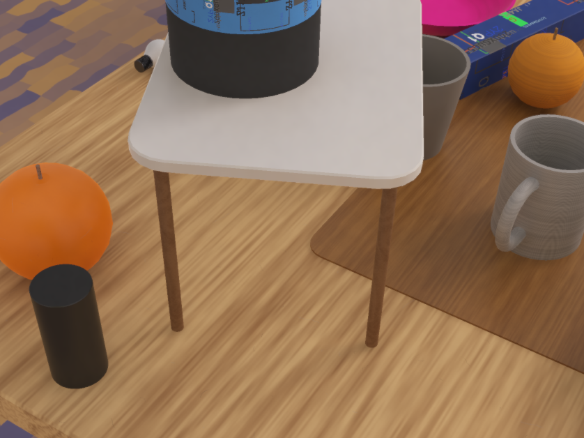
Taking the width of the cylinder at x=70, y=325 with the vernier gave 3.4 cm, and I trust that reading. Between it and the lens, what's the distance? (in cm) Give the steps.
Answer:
Physical span = 3.4 cm (given)
Endpoints: (40, 333), (99, 319)
Span in the image = √((99 - 40)² + (333 - 319)²) = 61 px
Focal length ≈ 890 px
Distance = focal length × physical span / span in the image = 890 × 3.4 / 61 = 49.6 cm
